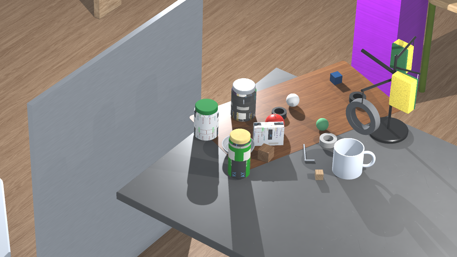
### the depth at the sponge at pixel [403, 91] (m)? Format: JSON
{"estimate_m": 4.73}

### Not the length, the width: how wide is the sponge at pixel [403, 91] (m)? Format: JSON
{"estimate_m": 0.08}

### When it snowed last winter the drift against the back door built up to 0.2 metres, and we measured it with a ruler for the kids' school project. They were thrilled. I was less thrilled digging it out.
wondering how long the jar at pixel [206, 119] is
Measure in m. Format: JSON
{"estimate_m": 0.13}

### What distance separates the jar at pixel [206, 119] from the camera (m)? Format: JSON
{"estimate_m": 4.79}

